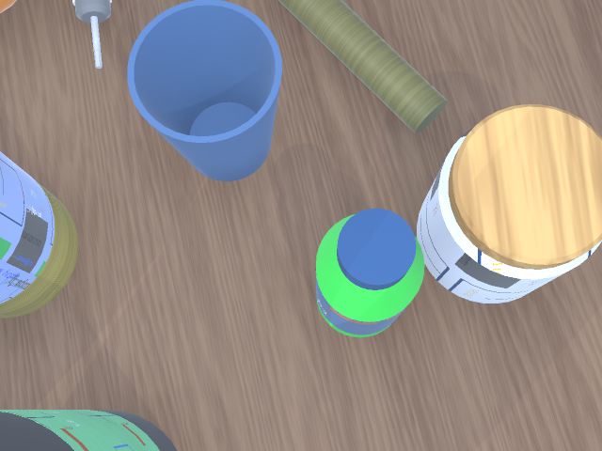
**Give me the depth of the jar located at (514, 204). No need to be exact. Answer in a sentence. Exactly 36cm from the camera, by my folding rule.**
Measured from the camera, the jar located at (514, 204) is 36cm away.

